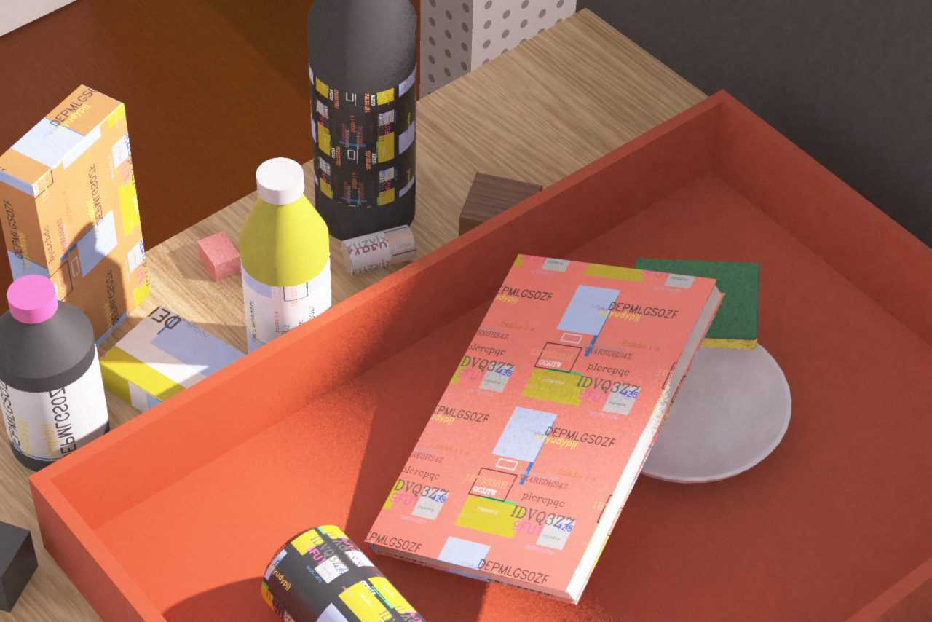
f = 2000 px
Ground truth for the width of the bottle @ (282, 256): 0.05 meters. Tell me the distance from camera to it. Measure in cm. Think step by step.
Physical size: about 5.0 cm (given)
Edge pixels: (240, 257), (328, 250)
Size in pixels = sqrt((328 - 240)^2 + (257 - 250)^2) = 88 px
Distance = focal length * physical size / size in pixels = 2000 * 5.0 / 88 = 113.6 cm
